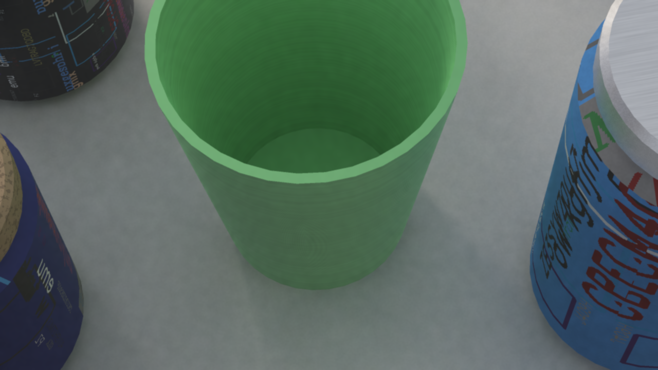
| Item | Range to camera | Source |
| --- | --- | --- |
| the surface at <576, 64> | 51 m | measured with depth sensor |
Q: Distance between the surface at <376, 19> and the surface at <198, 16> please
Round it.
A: approximately 6 cm
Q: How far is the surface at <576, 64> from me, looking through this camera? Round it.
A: It looks closer to 51 cm, so I'd double-check that 51 m.
